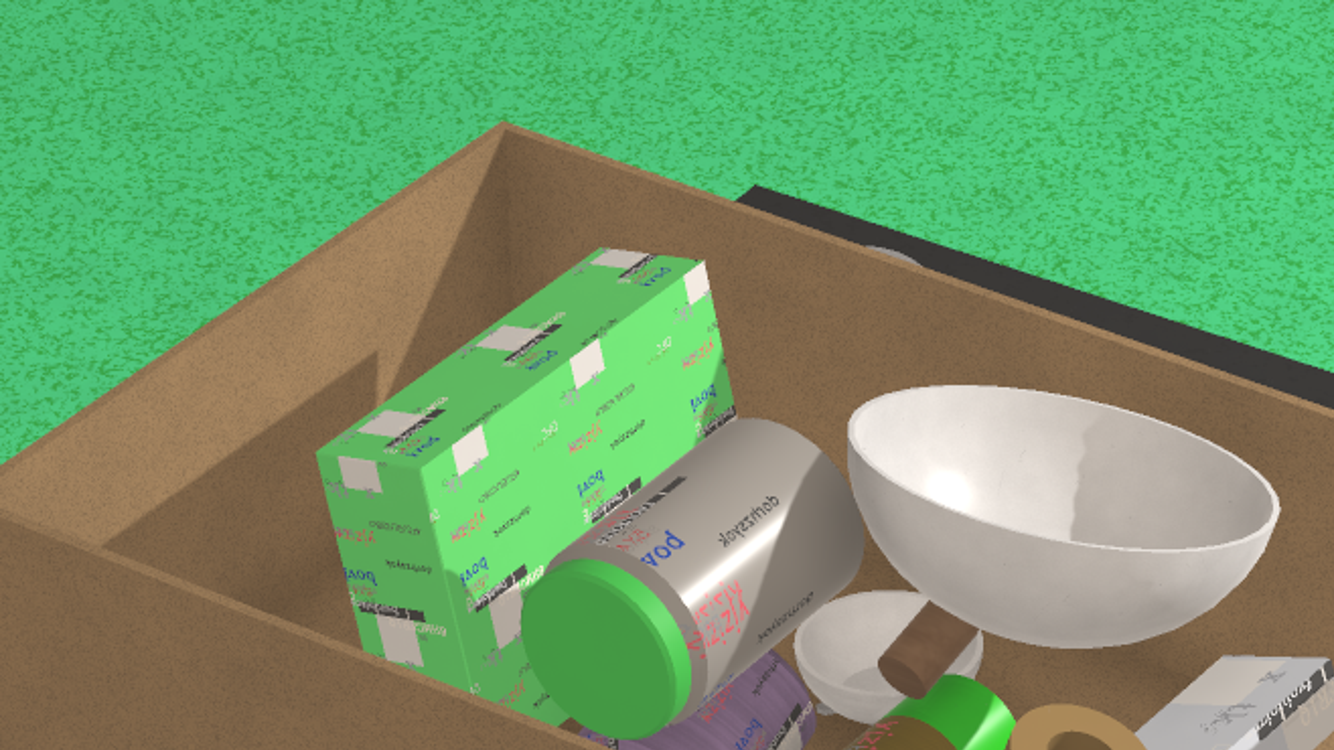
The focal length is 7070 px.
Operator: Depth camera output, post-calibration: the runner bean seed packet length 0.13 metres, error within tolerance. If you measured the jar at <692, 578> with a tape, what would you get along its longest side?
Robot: 0.16 metres
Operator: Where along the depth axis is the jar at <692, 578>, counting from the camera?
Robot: 3.01 metres
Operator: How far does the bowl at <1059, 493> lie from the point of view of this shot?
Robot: 3.19 metres
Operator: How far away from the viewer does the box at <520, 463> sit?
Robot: 3.17 metres
